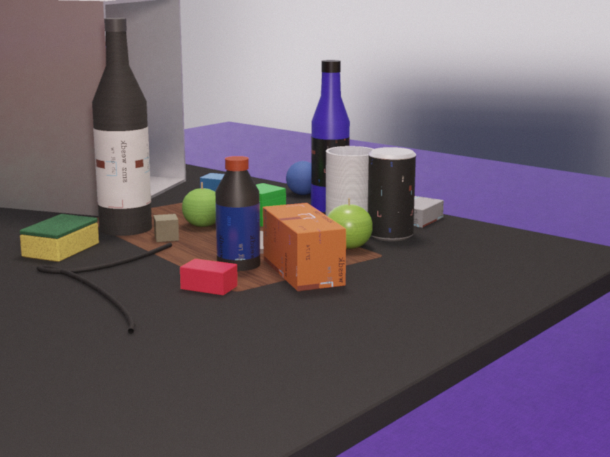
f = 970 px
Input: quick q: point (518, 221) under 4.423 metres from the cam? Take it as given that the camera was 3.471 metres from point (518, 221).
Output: Yep
